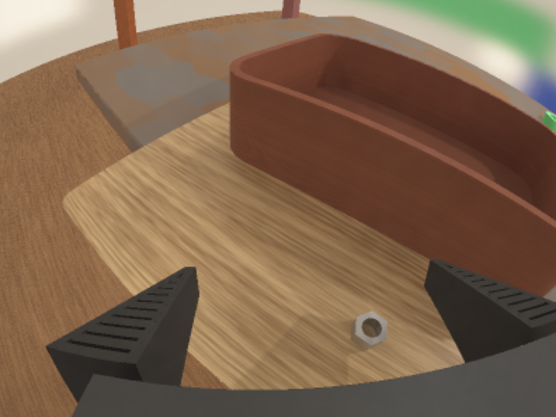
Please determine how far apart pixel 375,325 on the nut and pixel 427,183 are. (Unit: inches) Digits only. 3.1
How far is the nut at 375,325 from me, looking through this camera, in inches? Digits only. 5.5
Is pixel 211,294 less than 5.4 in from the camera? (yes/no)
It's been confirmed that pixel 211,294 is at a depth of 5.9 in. no
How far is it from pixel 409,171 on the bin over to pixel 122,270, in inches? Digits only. 6.5
